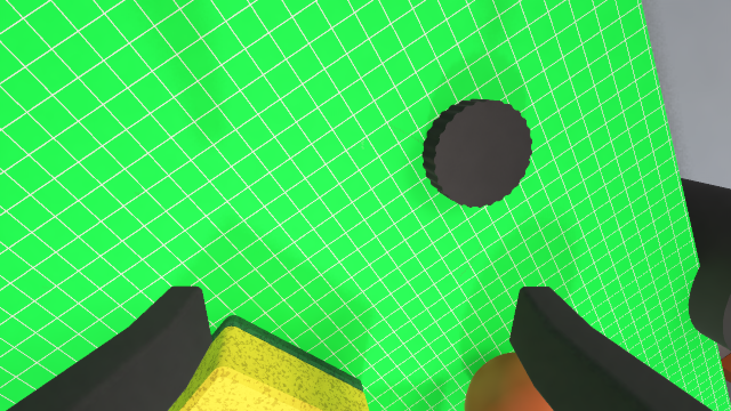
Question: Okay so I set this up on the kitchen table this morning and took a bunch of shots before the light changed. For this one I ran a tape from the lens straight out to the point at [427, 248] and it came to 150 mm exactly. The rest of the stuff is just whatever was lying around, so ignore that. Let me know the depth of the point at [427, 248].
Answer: 150 mm

